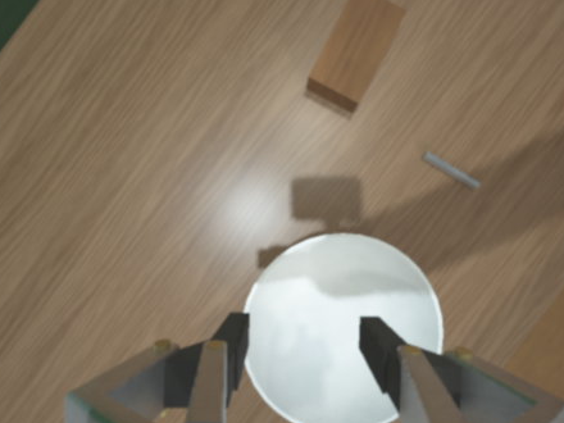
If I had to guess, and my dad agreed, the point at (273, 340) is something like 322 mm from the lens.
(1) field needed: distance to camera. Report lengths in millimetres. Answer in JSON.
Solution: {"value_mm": 269}
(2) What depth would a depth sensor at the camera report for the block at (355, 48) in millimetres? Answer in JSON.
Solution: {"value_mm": 257}
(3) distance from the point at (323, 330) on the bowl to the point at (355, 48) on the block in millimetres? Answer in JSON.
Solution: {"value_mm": 266}
